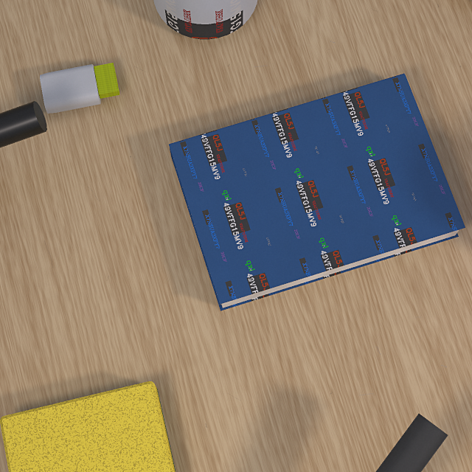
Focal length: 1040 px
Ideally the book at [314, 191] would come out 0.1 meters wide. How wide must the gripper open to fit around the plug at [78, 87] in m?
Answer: I'd put it at 0.03 meters.
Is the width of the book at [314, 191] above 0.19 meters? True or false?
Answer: false
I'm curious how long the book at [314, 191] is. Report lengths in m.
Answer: 0.18 meters, roughly.
